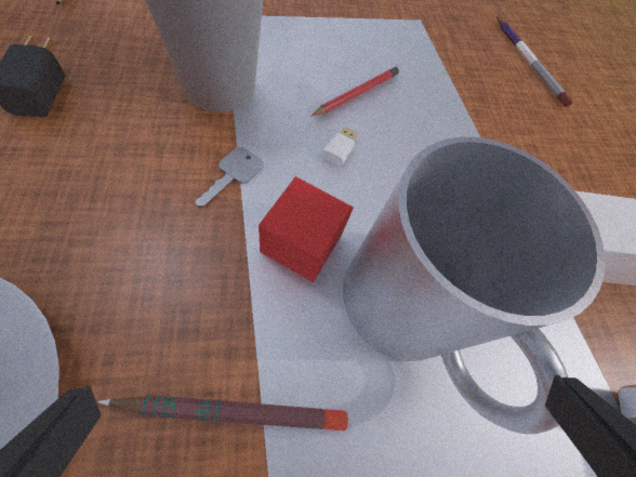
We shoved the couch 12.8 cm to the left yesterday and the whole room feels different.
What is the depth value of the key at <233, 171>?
about 23.7 cm
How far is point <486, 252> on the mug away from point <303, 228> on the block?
about 10.4 cm
